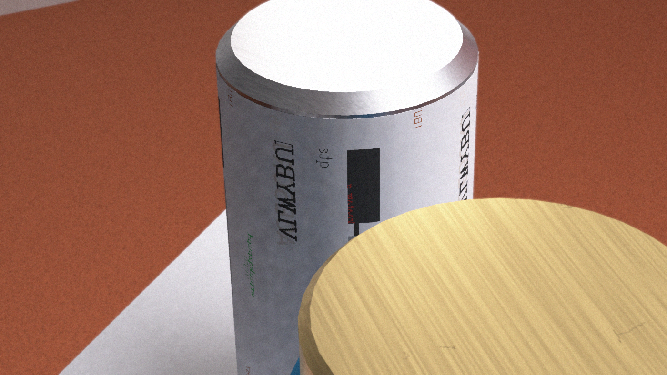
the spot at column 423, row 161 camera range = 35.2 cm
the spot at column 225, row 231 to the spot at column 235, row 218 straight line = 13.3 cm
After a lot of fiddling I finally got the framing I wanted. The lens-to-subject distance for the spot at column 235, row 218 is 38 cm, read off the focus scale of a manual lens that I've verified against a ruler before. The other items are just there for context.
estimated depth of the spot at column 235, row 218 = 38 cm
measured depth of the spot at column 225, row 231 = 51.3 cm
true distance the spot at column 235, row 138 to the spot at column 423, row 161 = 4.8 cm
